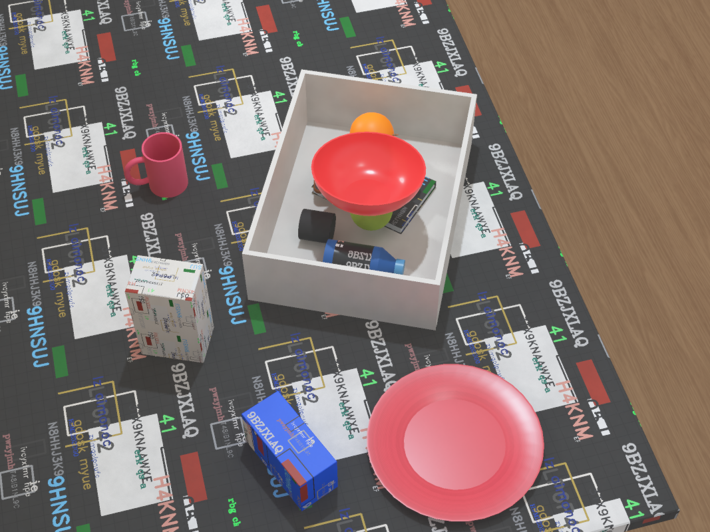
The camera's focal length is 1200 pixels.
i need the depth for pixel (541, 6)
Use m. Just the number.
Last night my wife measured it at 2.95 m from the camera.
2.95
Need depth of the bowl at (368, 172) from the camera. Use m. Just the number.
1.62
